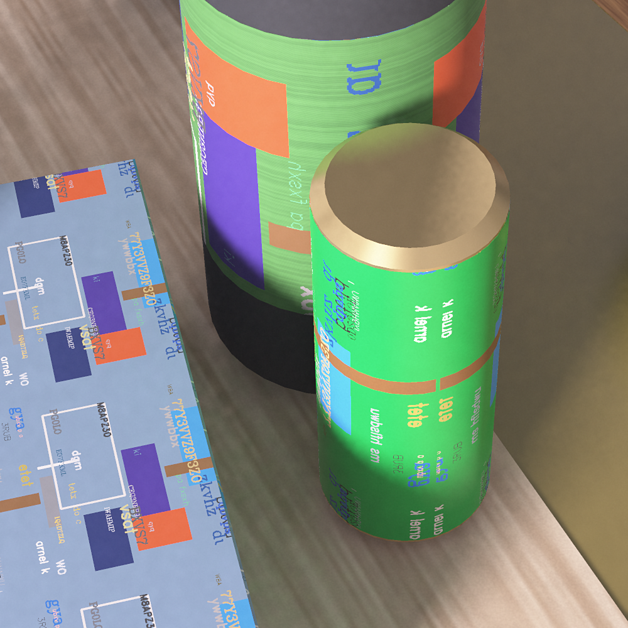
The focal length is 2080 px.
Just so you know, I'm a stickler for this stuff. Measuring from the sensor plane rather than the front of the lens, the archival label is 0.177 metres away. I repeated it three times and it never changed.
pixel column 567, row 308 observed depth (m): 0.692
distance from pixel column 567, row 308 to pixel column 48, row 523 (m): 0.216
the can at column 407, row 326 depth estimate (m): 0.549
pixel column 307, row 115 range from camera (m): 0.573
